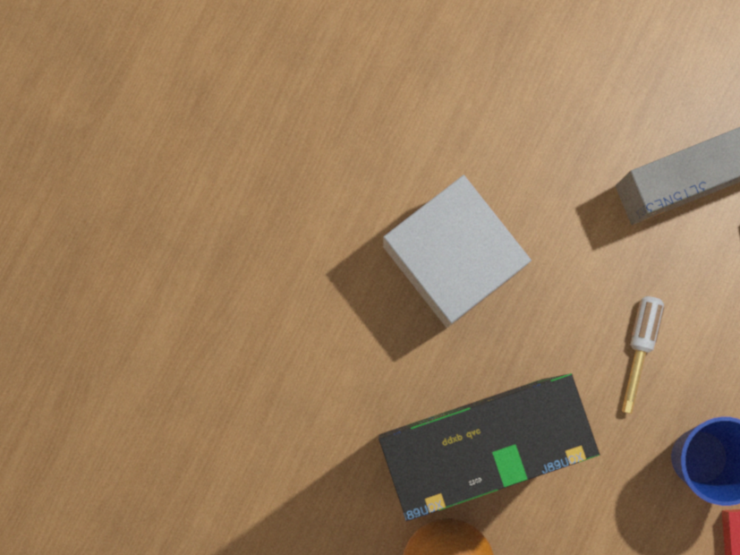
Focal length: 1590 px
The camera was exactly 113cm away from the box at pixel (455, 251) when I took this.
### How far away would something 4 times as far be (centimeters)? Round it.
452

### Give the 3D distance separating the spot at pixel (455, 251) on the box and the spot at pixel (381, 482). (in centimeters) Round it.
19

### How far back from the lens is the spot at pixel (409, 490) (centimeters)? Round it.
100

